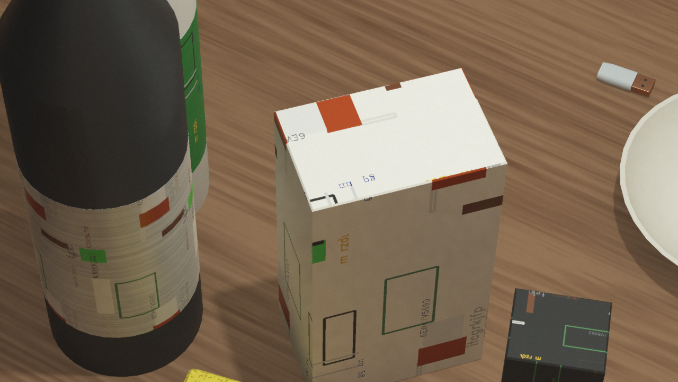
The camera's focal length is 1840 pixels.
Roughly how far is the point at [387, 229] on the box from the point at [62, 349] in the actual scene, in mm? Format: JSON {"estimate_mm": 232}
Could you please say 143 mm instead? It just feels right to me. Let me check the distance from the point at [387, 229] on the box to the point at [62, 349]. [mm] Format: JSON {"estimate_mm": 232}
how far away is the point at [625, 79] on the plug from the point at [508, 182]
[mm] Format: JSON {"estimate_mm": 110}
